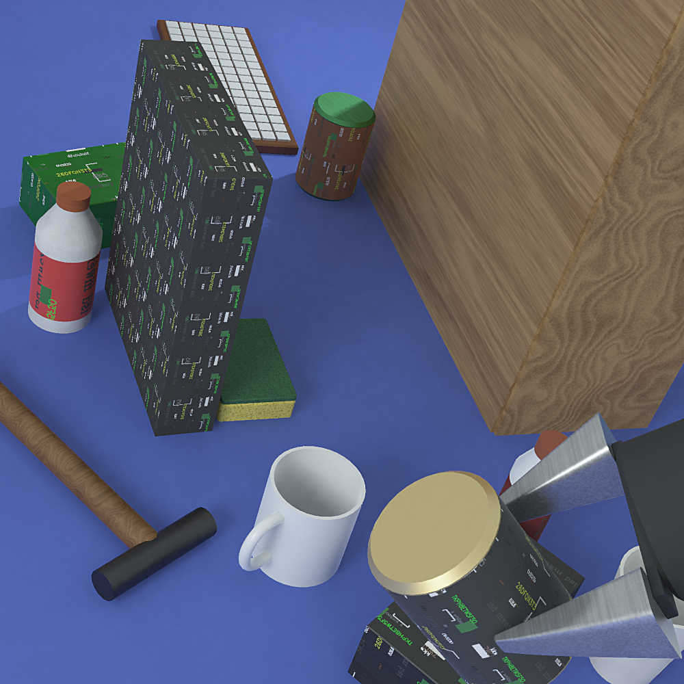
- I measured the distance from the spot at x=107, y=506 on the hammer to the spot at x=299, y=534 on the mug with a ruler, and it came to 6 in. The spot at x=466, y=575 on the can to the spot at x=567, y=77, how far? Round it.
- 23 in
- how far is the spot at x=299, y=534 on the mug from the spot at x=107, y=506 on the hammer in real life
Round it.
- 6 in
